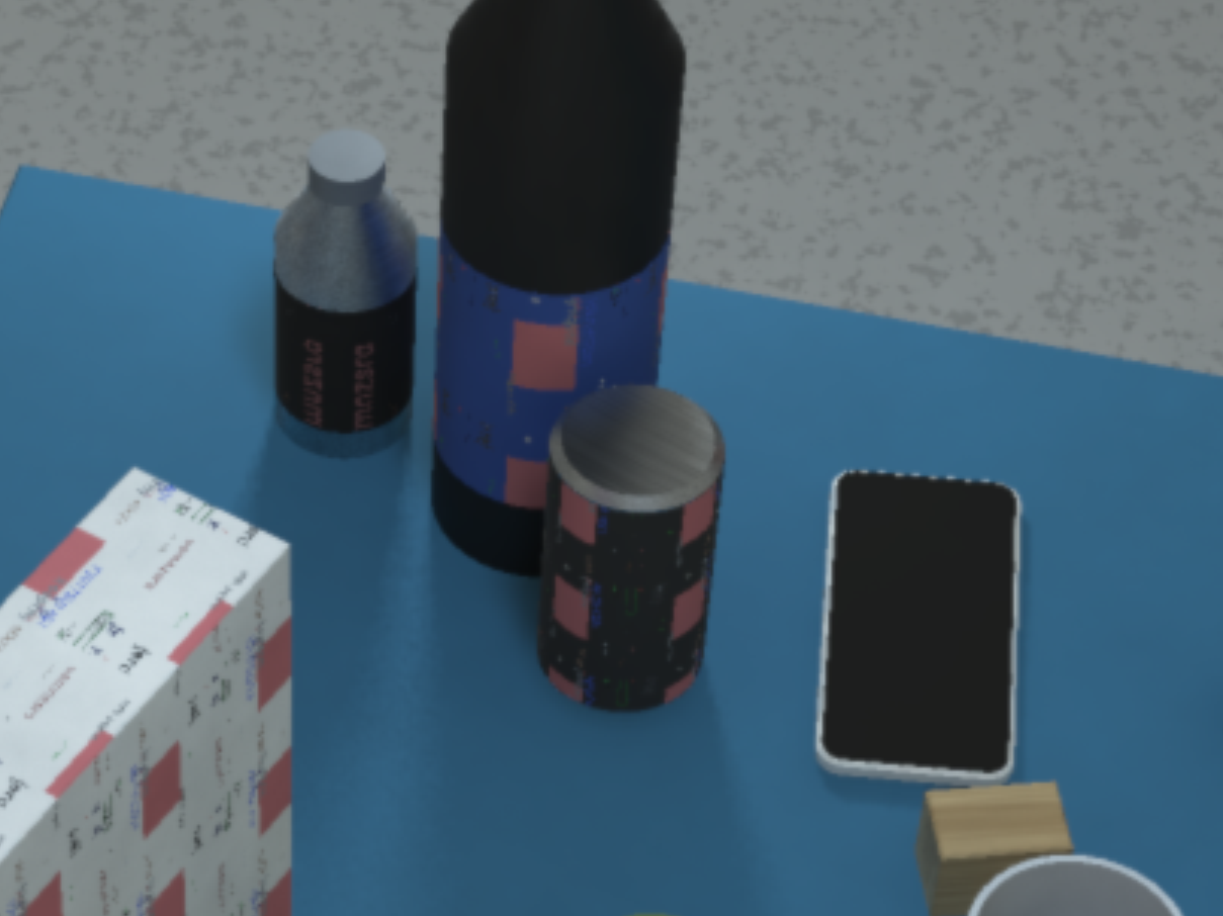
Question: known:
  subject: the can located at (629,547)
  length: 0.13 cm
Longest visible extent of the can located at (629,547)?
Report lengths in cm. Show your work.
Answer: 0.13 cm can't be right, so I'll go by the picture.
Depth ≈ 169.7 cm
Edges: (613, 712), (643, 385)
Size in pixels = √((643 − 613)² + (712 − 385)²) = 328 px
Focal length ≈ 4430 px
True size = depth × size in pixels ÷ focal length = 169.7 × 328 ÷ 4430 = 12.6 cm
